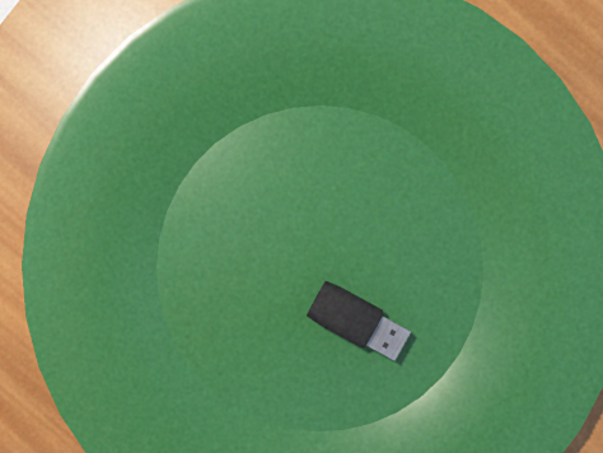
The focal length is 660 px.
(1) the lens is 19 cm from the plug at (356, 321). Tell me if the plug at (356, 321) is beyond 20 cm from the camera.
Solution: No
